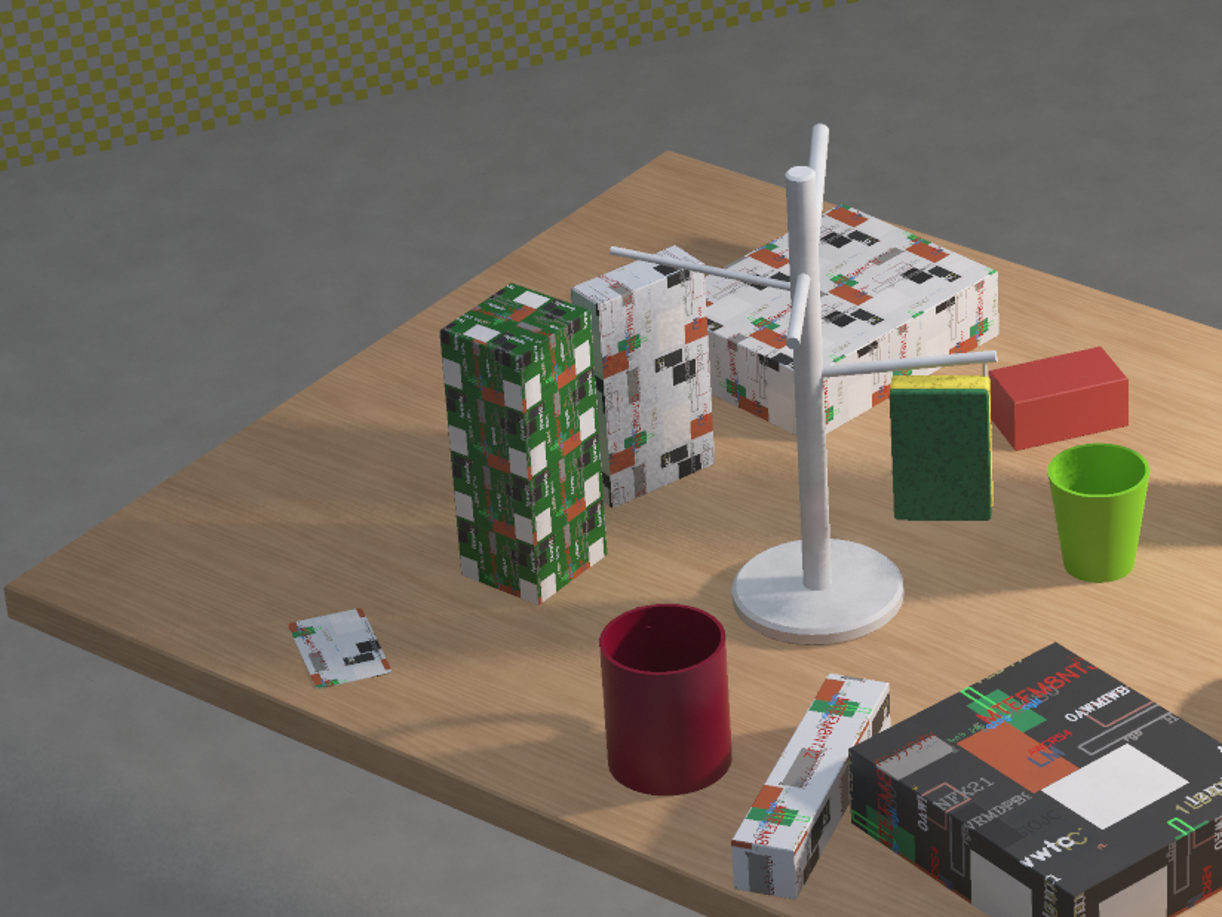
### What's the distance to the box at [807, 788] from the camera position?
3.12 metres

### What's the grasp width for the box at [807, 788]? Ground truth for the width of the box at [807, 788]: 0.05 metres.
0.05 metres

